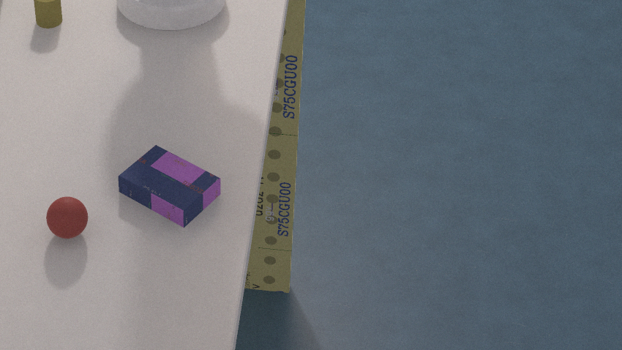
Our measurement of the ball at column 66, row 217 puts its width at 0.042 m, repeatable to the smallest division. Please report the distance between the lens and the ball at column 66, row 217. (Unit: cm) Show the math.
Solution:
Real size ≈ 4.2 cm (your figure)
Edges: (46, 217), (87, 217)
Size in the image = 87 - 46 = 41 px
Focal length ≈ 1230 px
Depth = focal length · real size / size in the image = 1230 · 4.2 / 41 = 126.0 cm
